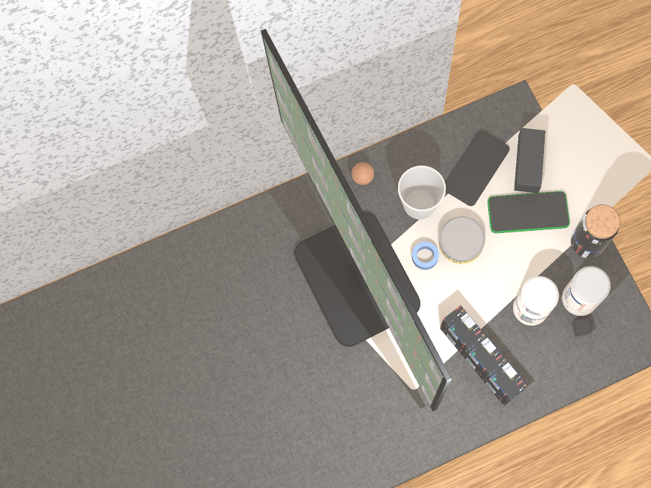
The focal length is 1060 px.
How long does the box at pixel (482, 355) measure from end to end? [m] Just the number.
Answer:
0.18
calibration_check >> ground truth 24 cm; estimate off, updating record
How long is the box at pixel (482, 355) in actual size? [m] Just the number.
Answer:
0.24
